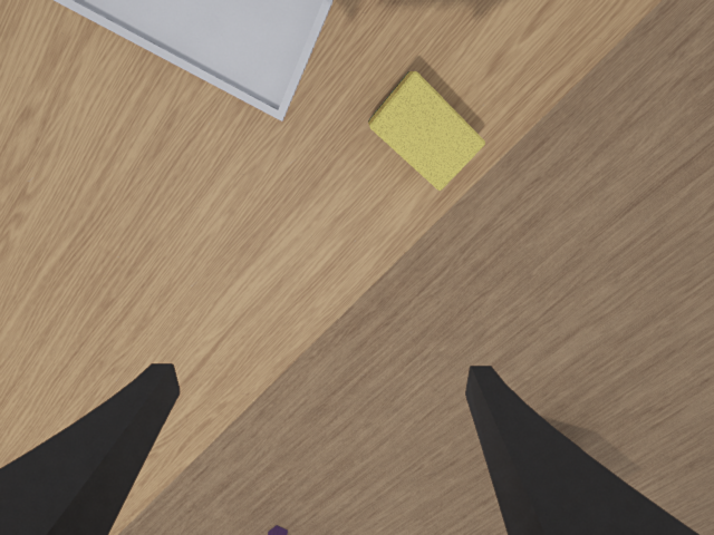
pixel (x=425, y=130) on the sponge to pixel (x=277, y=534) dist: 200.3 cm
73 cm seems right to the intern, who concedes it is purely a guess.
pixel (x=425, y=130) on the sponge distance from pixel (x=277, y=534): 200.3 cm
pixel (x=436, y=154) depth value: 36.1 cm
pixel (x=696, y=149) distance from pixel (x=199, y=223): 134.3 cm
